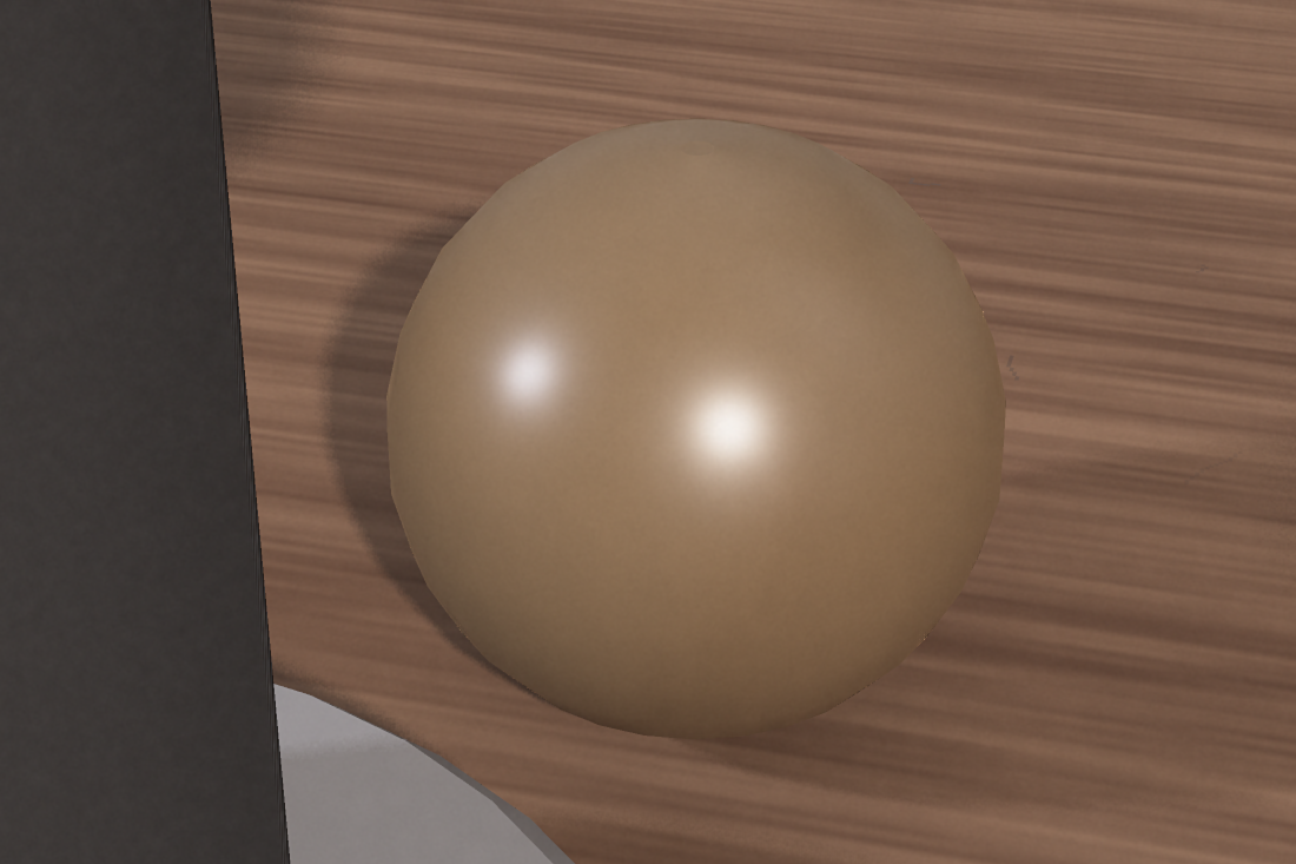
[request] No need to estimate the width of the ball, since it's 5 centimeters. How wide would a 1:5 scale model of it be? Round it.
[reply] Going by the figure you gave, it's 1 centimeter.
